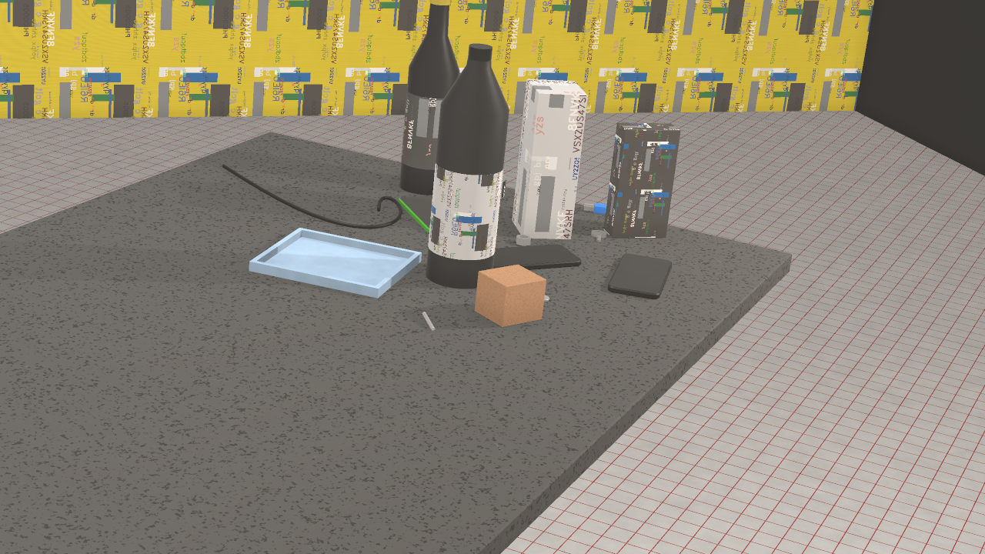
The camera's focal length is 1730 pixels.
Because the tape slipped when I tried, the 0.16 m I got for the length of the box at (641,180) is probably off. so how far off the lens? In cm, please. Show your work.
True span ≈ 16.9 cm
Endpoints: (635, 237), (649, 123)
Apparent span = √((649 - 635)² + (237 - 123)²) = 115 px
Distance from the camera = focal length · true span / apparent span = 1730 · 16.9 / 115 = 254.2 cm
